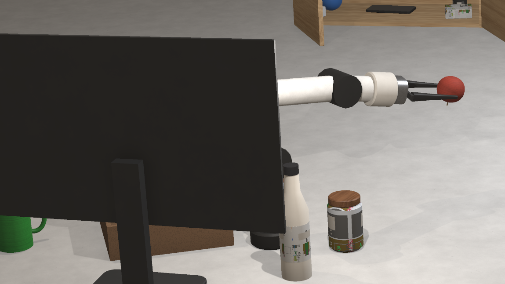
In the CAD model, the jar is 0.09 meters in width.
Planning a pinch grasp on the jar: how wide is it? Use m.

0.09

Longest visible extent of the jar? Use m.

0.16

